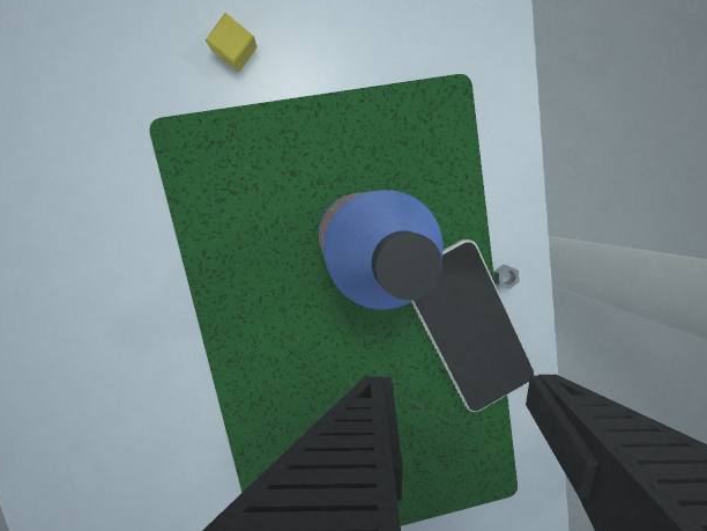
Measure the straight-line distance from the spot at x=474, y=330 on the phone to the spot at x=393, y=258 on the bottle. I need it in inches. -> 9.2 inches
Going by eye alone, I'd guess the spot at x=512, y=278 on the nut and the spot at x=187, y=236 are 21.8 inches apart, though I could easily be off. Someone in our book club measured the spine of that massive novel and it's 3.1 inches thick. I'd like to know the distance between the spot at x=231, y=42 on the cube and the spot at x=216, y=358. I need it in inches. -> 10.1 inches
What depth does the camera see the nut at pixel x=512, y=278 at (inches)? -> 15 inches
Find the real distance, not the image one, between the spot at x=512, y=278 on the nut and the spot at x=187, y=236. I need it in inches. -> 11.5 inches
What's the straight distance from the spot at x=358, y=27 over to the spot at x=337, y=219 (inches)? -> 8 inches
